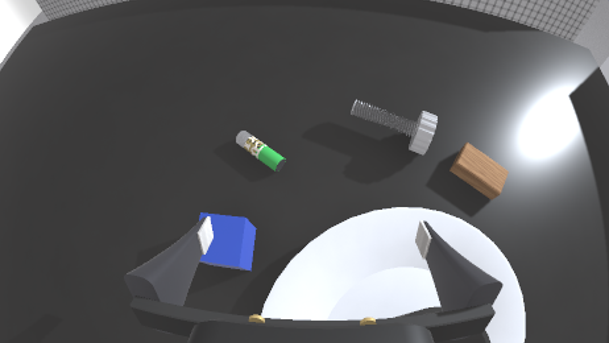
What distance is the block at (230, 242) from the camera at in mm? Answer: 197 millimeters
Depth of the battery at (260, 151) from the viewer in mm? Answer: 252 millimeters
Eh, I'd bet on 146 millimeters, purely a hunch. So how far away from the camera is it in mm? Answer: 252 millimeters
